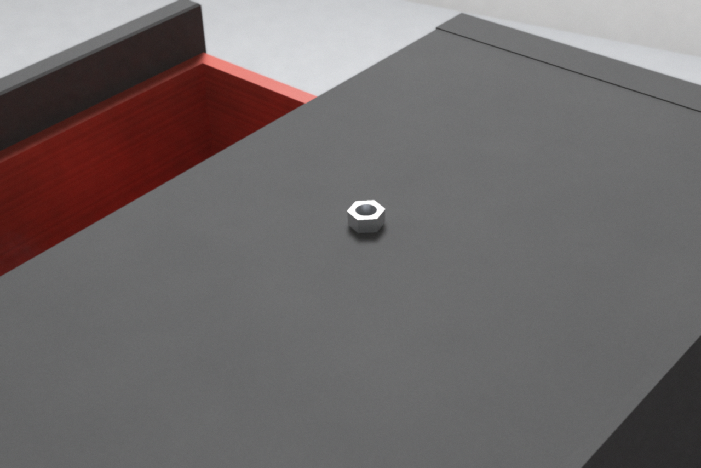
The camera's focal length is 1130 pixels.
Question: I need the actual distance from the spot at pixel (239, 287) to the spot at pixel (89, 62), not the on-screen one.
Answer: 209 mm.

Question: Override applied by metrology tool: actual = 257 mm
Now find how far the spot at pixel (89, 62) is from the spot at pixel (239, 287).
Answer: 257 mm.

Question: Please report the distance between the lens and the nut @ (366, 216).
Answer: 406 mm.

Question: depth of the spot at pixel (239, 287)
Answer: 385 mm.

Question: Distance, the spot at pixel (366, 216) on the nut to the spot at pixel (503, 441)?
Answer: 113 mm.

